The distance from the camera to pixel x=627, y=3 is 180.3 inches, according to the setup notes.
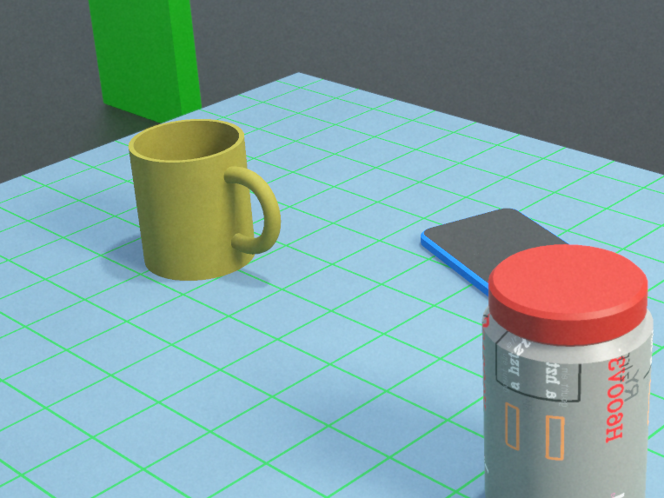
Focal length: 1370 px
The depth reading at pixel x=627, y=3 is 180.3 inches.
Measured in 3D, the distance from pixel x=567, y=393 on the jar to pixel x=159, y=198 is 14 inches.
